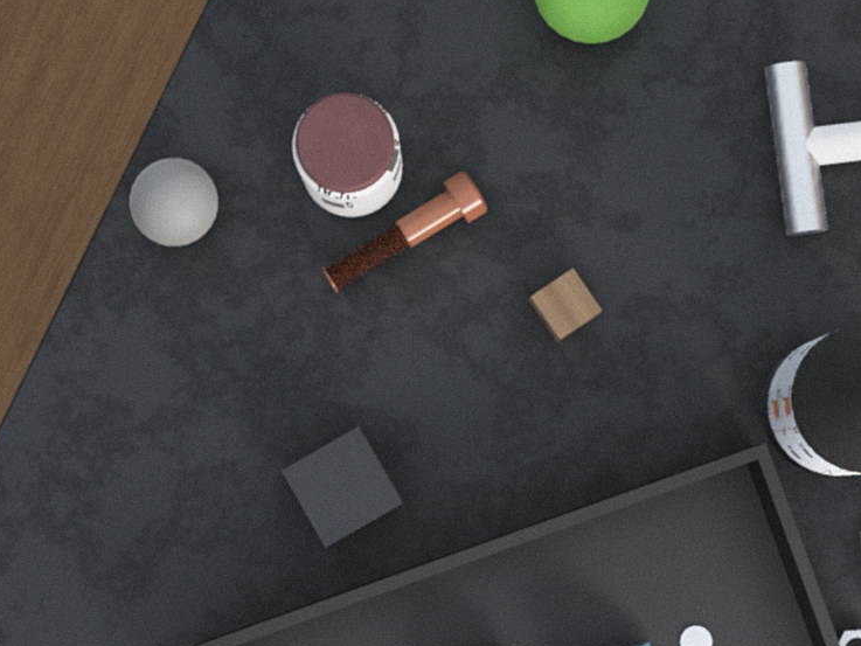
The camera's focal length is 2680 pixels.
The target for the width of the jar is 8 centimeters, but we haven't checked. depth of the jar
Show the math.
Real span: about 6.5 cm
Endpoints: (301, 177), (396, 130)
Span in pixels = sqrt((396 - 301)^2 + (177 - 130)^2) = 106 px
Depth = focal length * real span / span in pixels = 2680 * 6.5 / 106 = 164.3 cm
